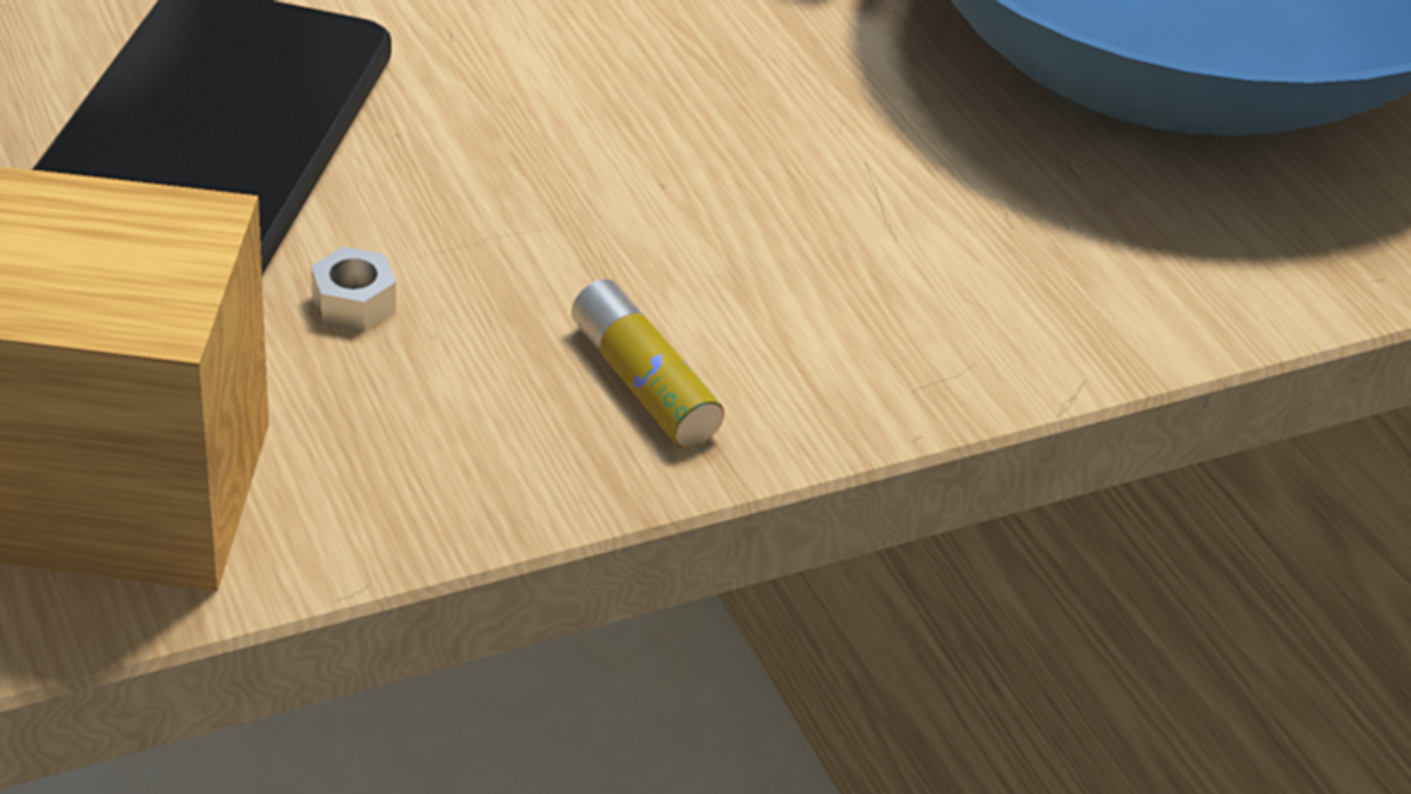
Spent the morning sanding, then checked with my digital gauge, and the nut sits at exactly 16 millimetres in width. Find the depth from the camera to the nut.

approximately 438 millimetres

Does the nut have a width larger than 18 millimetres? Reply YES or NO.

NO

